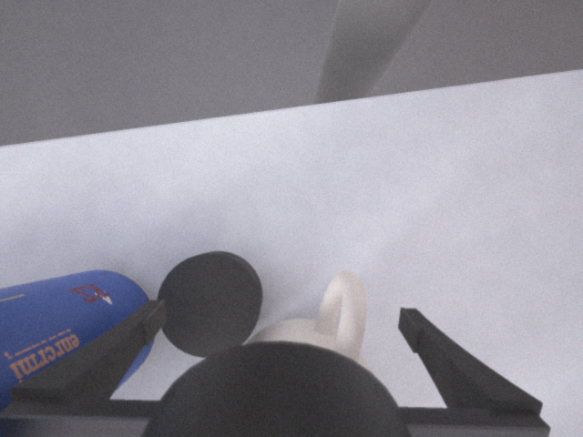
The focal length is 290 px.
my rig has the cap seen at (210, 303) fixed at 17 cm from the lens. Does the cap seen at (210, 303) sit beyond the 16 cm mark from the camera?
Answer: Yep.
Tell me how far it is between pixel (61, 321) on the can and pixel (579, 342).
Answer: Straight line: 31 cm.
